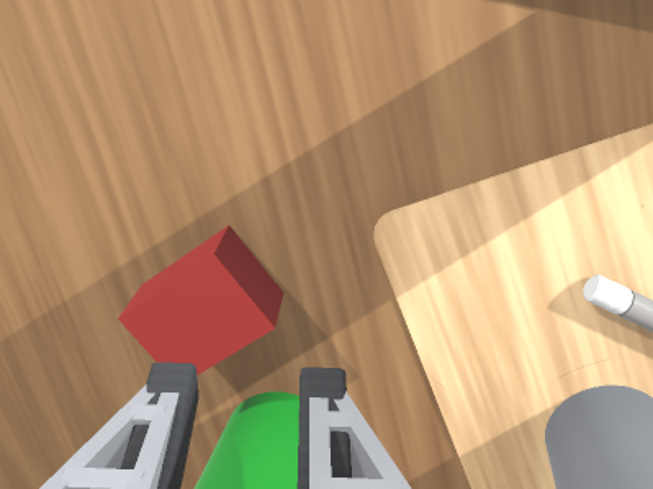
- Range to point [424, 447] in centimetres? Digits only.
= 28.7
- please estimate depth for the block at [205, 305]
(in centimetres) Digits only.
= 23.1
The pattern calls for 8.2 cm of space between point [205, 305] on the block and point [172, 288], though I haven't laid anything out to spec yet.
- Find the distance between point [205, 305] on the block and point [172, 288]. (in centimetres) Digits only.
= 1.4
